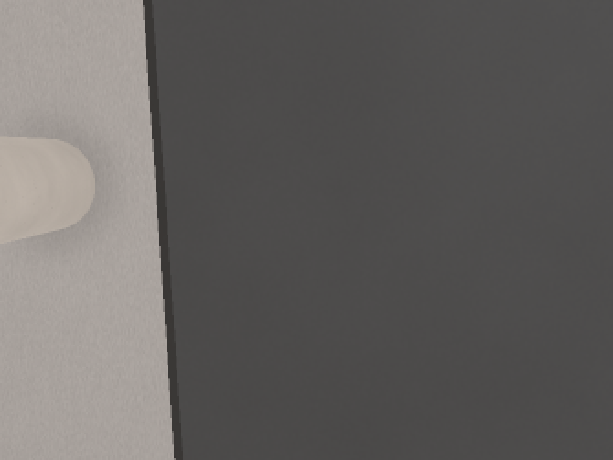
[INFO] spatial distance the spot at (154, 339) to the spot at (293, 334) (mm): 909
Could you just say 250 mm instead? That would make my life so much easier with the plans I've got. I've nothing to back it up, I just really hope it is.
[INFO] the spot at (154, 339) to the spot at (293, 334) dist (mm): 909
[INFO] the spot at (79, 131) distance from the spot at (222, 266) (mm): 911
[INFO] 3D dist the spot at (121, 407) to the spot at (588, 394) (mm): 944
